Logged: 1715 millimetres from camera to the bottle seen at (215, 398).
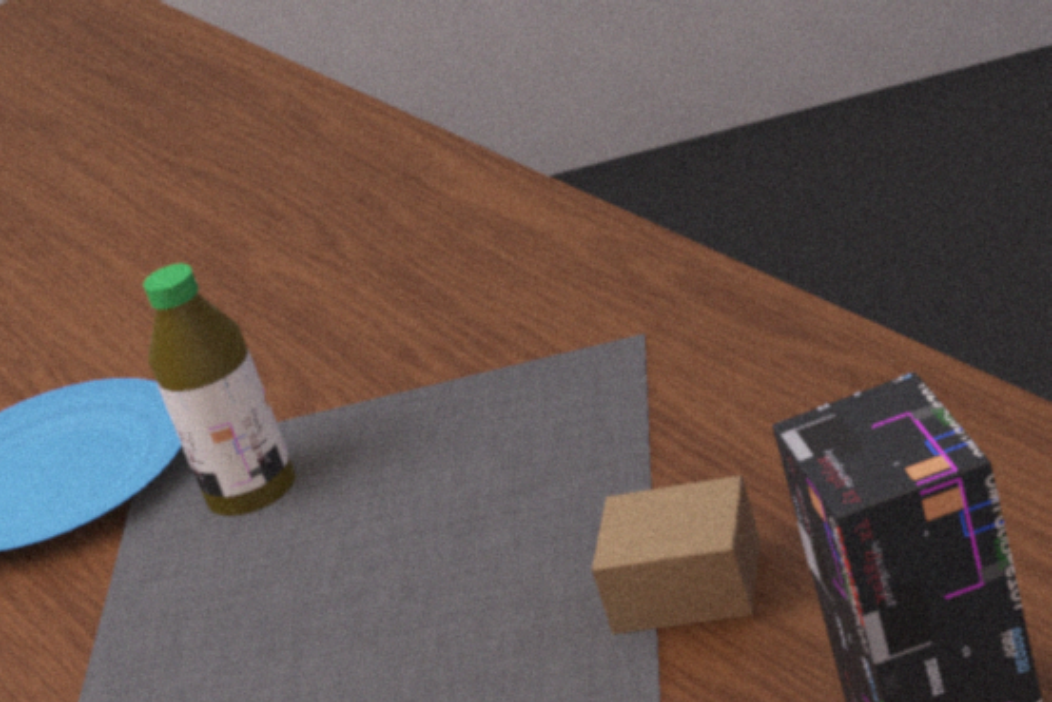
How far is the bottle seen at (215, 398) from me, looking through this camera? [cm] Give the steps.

Depth ≈ 171.5 cm, as given
So the depth is 171.5 cm.
